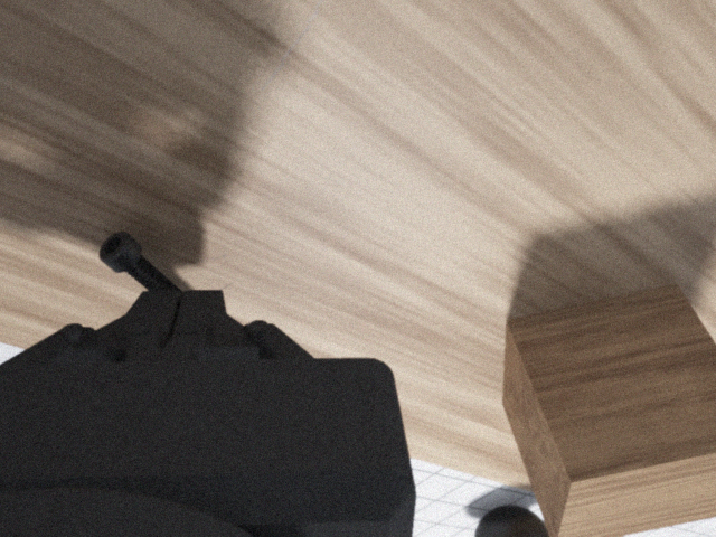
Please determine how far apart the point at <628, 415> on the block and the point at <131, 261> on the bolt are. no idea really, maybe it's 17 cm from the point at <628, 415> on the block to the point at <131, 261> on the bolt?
Approximately 14.3 cm

